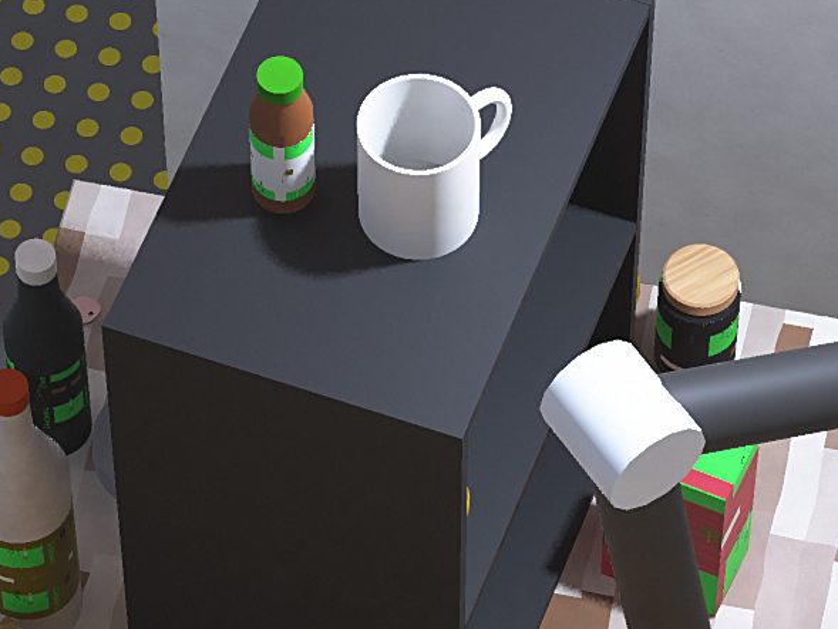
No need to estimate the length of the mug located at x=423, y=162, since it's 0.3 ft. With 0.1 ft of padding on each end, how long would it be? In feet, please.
0.5

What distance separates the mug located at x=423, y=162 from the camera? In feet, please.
9

